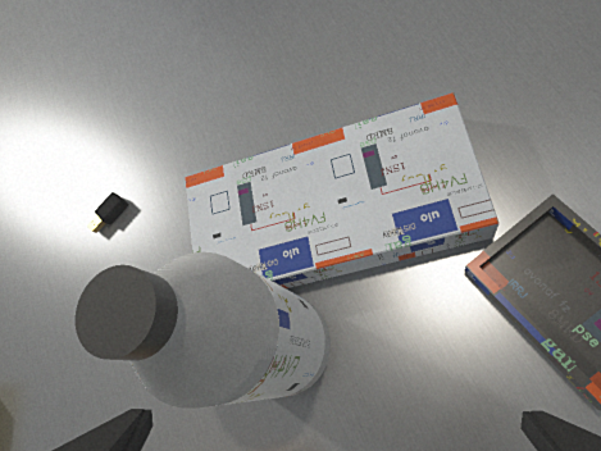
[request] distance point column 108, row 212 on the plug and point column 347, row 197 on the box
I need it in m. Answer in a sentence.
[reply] The vector from point column 108, row 212 on the plug to point column 347, row 197 on the box has a length of 0.193 m.
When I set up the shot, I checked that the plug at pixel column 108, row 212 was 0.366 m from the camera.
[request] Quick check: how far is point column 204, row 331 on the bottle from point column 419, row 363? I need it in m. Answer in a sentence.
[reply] Measured point to point, point column 204, row 331 on the bottle and point column 419, row 363 are 0.16 m apart.
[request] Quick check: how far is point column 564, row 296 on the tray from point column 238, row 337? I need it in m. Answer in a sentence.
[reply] The direct distance between point column 564, row 296 on the tray and point column 238, row 337 works out to 0.195 m.
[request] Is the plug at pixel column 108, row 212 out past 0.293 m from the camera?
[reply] Yes
